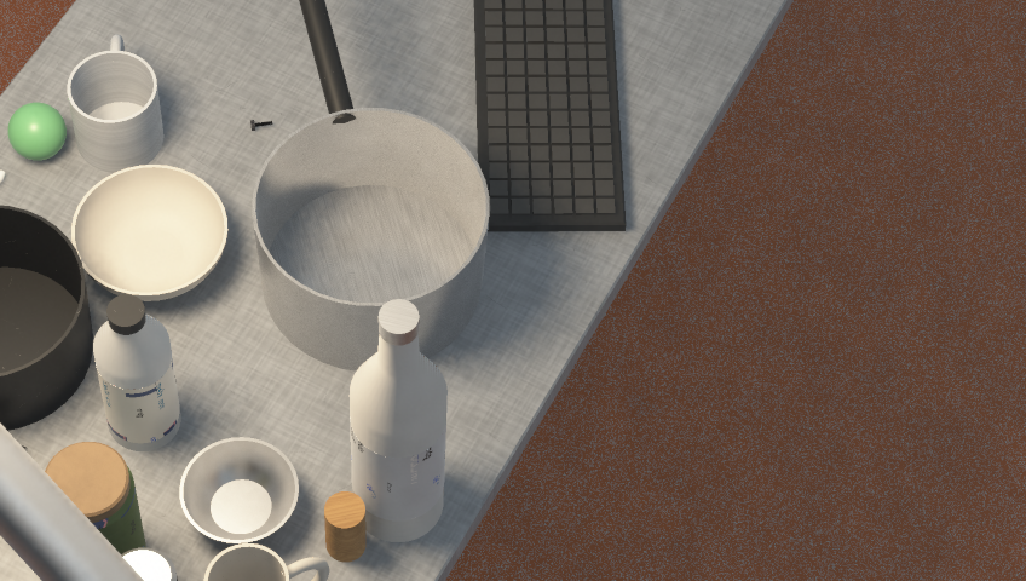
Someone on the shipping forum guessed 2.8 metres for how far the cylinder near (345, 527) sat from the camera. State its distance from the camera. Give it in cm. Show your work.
Real span: about 3.1 cm
Opposite edges: (326, 527), (364, 526)
Apparent span = sqrt((364 - 326)^2 + (527 - 526)^2) = 38 px
Focal length: about 2580 px
Depth = focal length * real span / apparent span = 2580 * 3.1 / 38 = 210.5 cm
